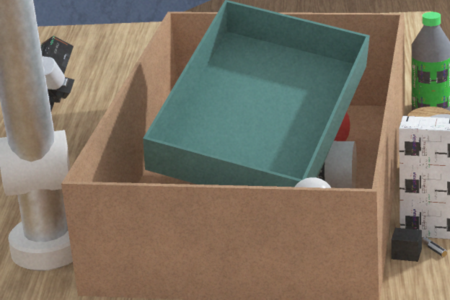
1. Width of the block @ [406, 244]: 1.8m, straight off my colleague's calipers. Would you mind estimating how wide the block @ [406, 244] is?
That 1.8m doesn't fit this picture. I'd estimate 0.04m.
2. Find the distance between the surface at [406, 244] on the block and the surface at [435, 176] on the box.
0.1m
